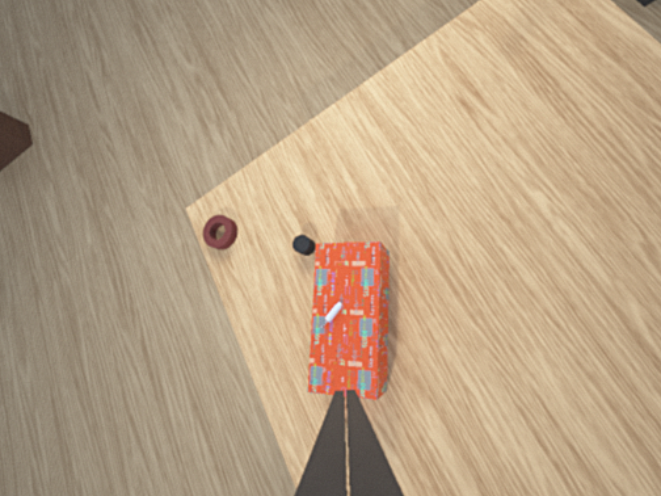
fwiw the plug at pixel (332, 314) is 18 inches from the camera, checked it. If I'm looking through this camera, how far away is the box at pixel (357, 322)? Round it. 18 inches
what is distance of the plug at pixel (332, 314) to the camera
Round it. 18 inches
